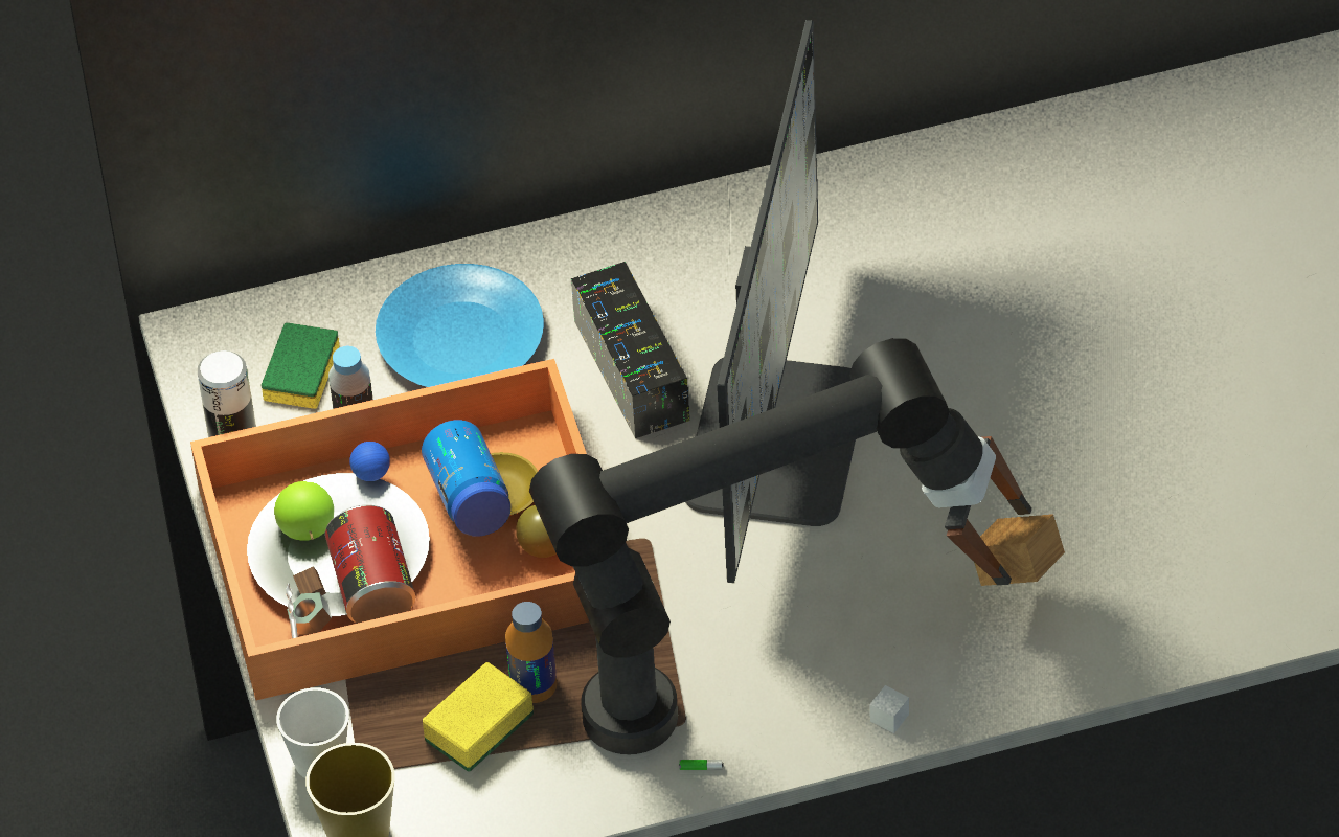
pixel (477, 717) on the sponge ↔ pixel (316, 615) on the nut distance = 0.21 m.
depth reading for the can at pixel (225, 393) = 5.33 m.
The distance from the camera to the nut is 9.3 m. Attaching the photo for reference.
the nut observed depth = 9.3 m.
